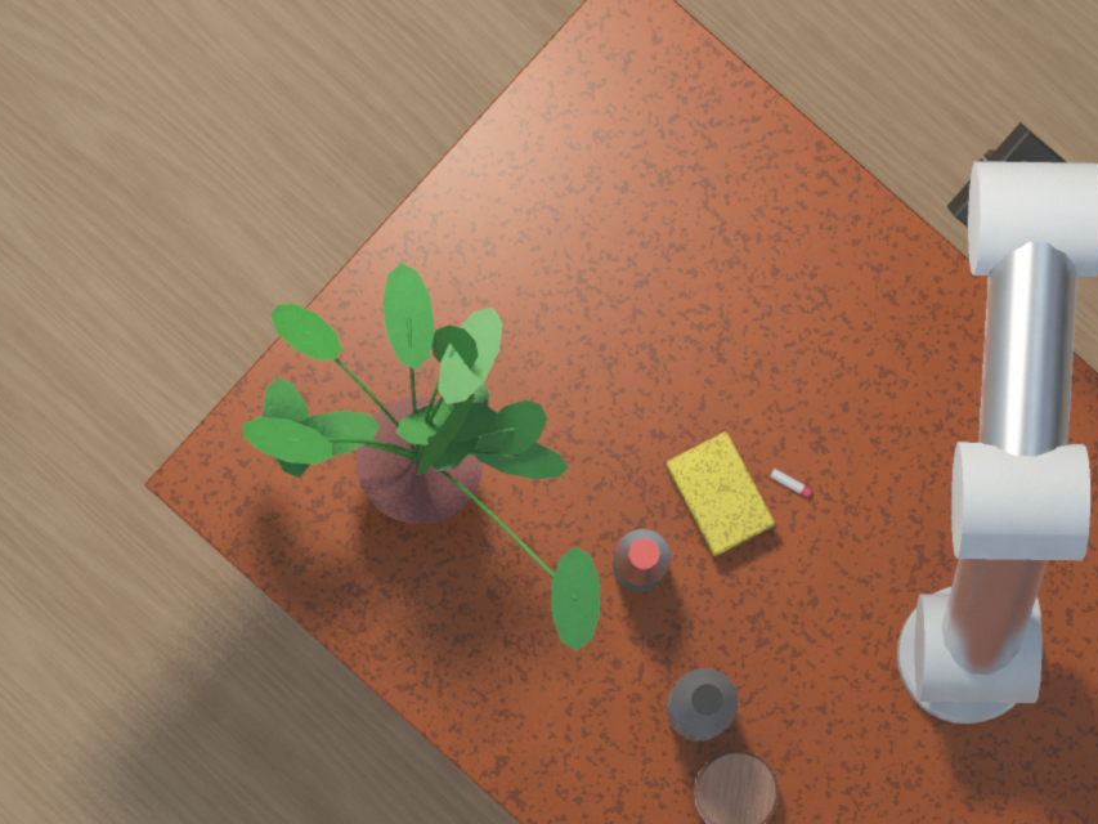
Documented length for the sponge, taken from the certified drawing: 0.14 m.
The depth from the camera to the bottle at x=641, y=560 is 5.77 m.
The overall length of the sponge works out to 0.14 m.
